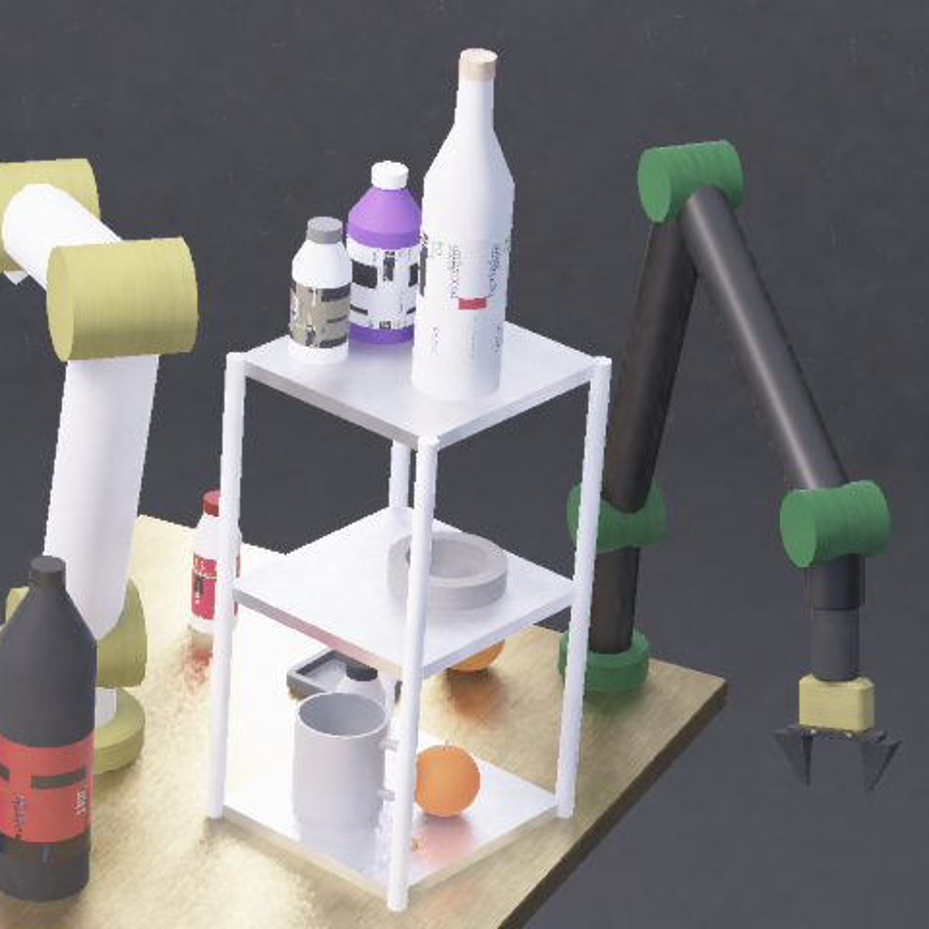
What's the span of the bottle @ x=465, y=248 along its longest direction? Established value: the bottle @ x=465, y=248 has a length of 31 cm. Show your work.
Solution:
Real size ≈ 31.0 cm, as given
There's nothing to calculate: the length is 31.0 cm.
